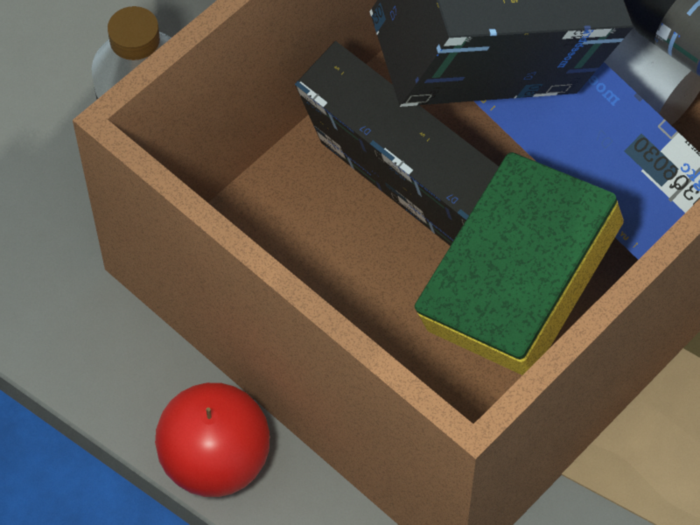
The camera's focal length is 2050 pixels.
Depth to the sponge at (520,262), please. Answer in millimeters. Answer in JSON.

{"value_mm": 1140}

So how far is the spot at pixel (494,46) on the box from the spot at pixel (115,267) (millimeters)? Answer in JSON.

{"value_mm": 293}

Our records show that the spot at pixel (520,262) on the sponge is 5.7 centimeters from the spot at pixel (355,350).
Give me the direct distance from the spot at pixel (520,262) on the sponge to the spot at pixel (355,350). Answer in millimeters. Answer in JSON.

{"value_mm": 57}

